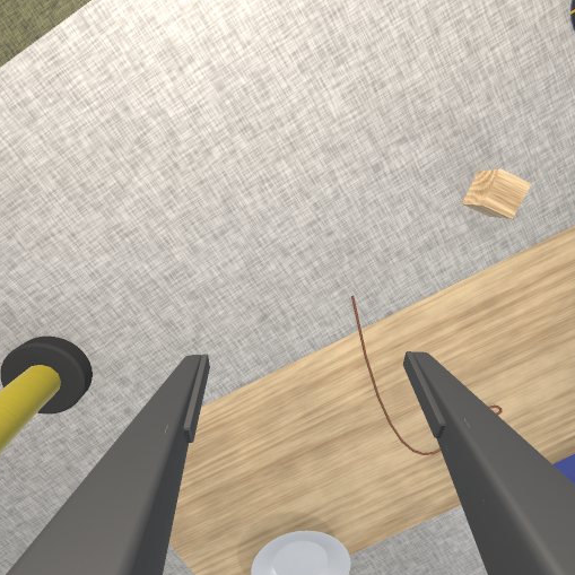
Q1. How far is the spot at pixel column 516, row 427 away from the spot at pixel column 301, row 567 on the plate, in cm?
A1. approx. 37.5 centimeters

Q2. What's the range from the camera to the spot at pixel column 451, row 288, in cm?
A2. approx. 42.1 centimeters

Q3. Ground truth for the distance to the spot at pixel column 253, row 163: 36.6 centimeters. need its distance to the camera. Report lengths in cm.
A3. 36.6 centimeters

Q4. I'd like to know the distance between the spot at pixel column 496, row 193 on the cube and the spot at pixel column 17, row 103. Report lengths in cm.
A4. approx. 48.4 centimeters

